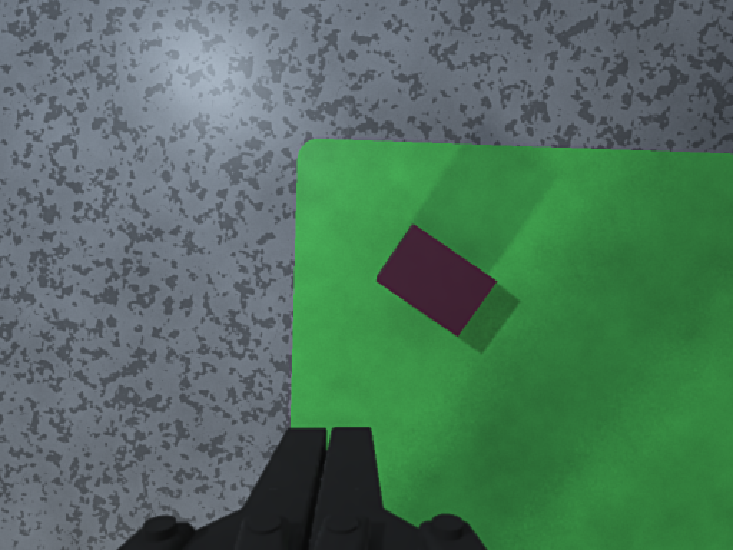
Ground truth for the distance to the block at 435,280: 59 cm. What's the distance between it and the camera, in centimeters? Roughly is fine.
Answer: 59 cm
